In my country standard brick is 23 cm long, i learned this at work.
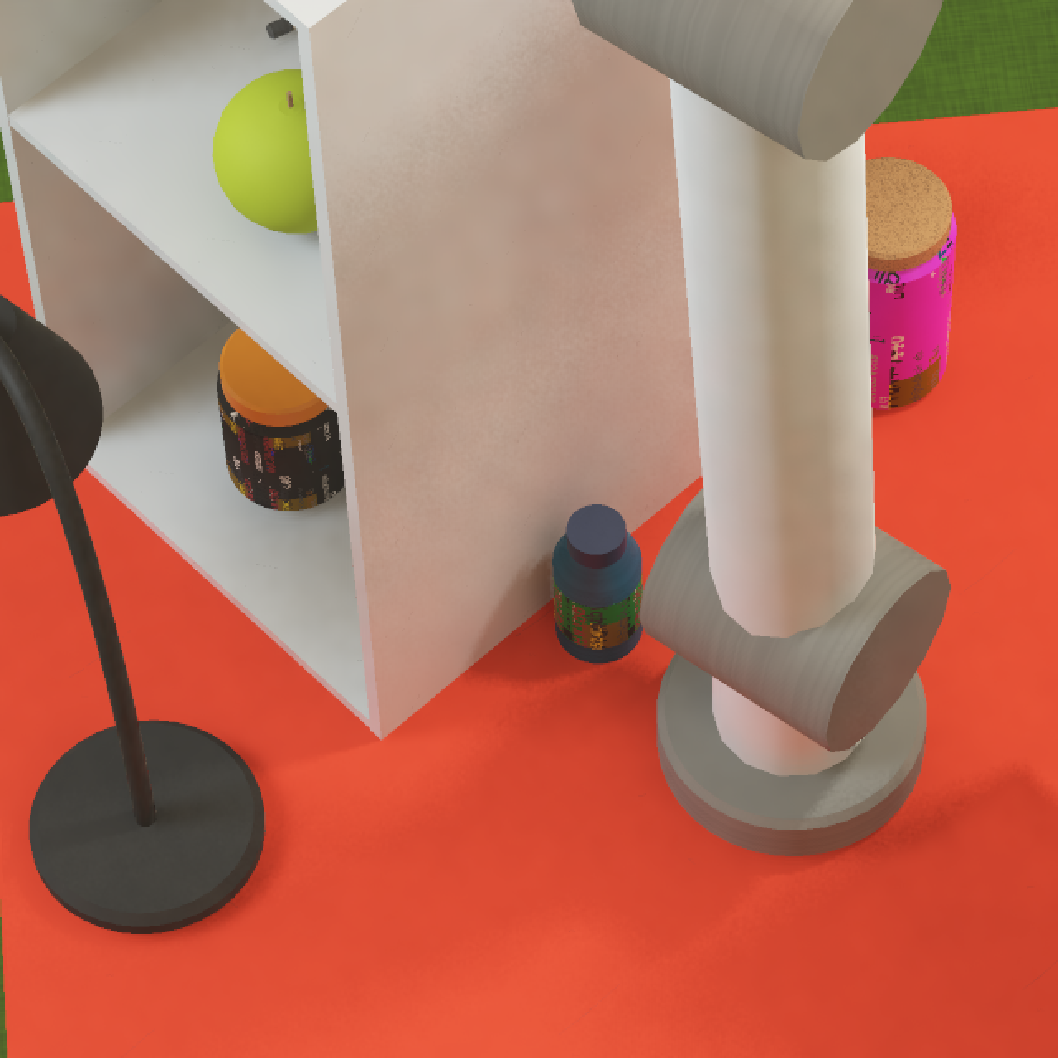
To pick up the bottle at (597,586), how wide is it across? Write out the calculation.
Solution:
Distance from the camera ≈ 268.9 cm
Endpoints: (554, 583), (642, 583)
Size in the image = 642 − 554 = 88 px
Focal length ≈ 5330 px
True size = distance from the camera × size in the image ÷ focal length = 268.9 × 88 ÷ 5330 = 4.4 cm
